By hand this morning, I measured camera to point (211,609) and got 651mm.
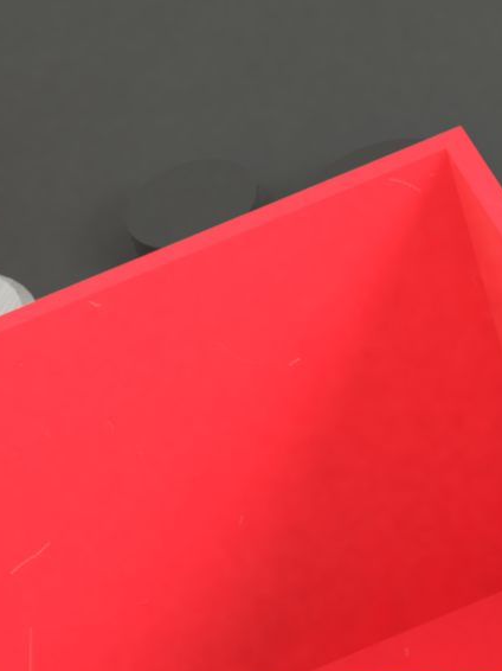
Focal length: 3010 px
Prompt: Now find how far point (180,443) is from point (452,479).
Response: 65mm

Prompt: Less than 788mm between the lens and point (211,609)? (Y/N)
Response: Y

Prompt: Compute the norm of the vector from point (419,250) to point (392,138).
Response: 204mm

